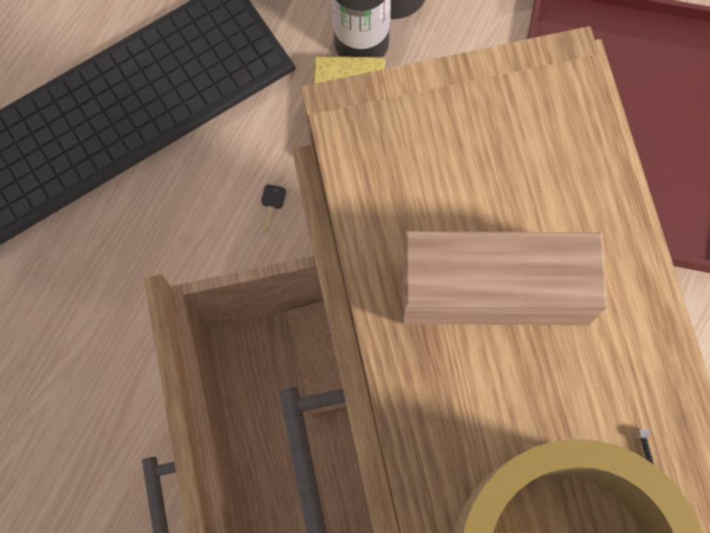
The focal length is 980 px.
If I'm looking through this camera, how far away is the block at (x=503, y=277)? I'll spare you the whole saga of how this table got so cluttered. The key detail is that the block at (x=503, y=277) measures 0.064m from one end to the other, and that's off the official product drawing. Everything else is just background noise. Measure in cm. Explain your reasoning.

Actual size ~ 6.4 cm (as stated)
Edge pixels: (403, 278), (604, 278)
Size in pixels = 604 - 403 = 201 px
Depth = focal length * actual size / size in pixels = 980 * 6.4 / 201 = 31.2 cm
